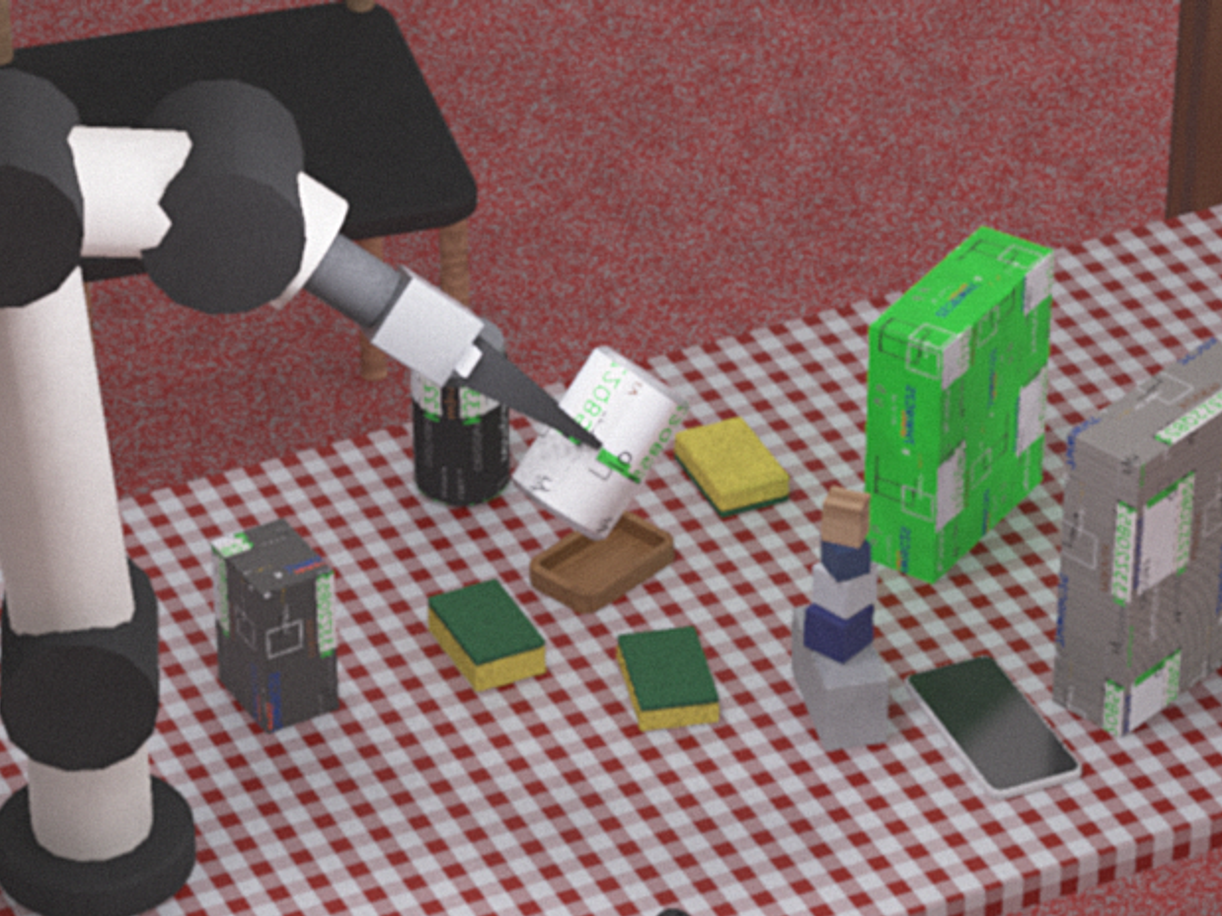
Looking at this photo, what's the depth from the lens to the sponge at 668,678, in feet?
Seen from the camera, the sponge at 668,678 lies at a depth of 12.8 feet.

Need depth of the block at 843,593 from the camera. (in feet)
In camera coordinates, the block at 843,593 has a depth of 12.6 feet.

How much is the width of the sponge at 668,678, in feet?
The sponge at 668,678 measures 0.2 feet across.

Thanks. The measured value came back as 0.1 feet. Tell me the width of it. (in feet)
In reality, the sponge at 668,678 is 0.1 feet wide.

